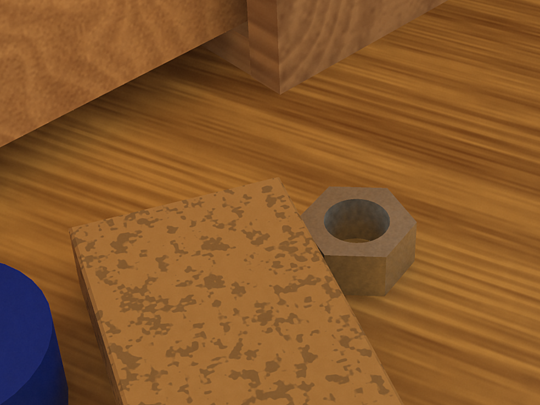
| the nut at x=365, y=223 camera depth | 300 mm |
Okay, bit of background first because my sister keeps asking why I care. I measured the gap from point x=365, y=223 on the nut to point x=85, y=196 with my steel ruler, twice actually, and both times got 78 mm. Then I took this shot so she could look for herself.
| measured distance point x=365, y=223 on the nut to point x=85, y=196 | 78 mm |
